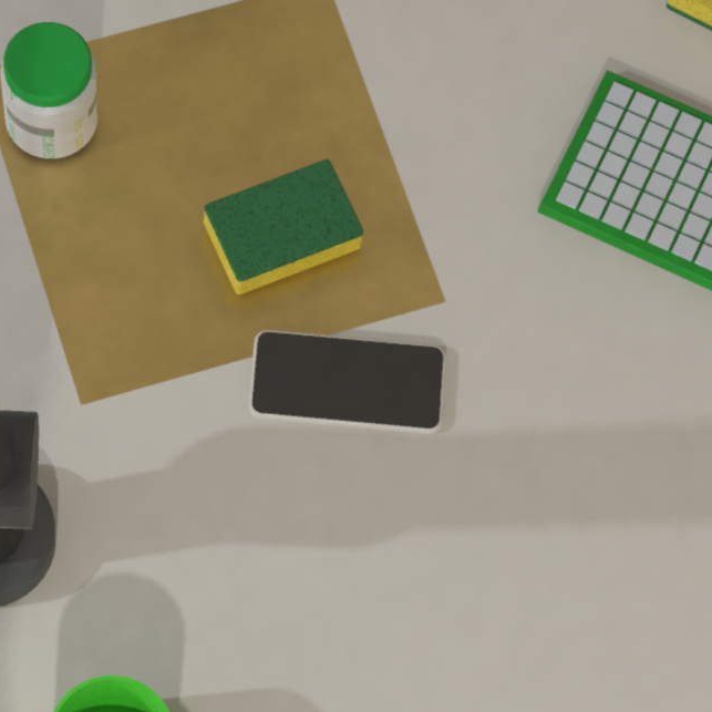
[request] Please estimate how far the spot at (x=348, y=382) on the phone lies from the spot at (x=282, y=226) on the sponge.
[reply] 0.13m
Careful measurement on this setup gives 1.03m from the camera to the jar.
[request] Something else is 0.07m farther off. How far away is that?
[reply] 1.1m
